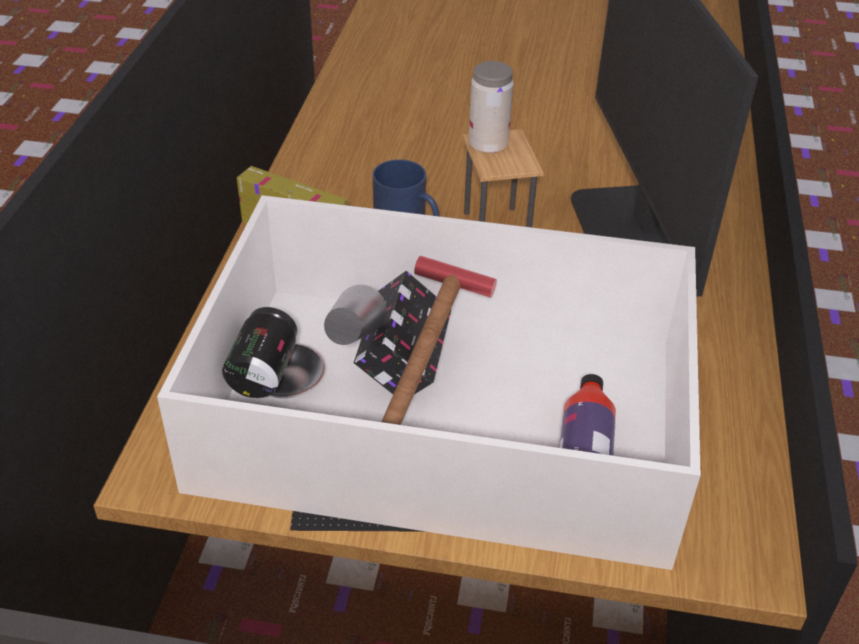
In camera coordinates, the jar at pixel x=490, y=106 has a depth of 1.53 metres.
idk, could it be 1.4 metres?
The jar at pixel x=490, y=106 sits 1.53 metres from the camera.
